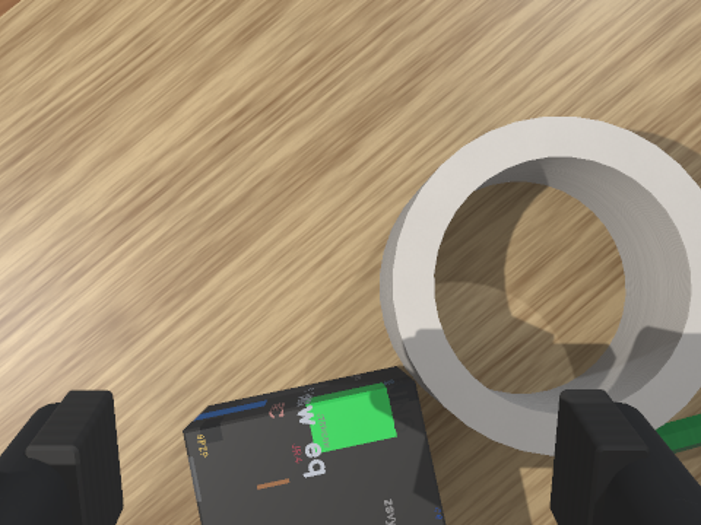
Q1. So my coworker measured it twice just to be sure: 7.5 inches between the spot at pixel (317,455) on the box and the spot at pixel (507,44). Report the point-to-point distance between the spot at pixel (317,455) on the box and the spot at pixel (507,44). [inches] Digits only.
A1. 7.5

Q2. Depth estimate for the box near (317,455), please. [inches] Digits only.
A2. 10

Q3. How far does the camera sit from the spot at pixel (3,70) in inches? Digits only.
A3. 12.5

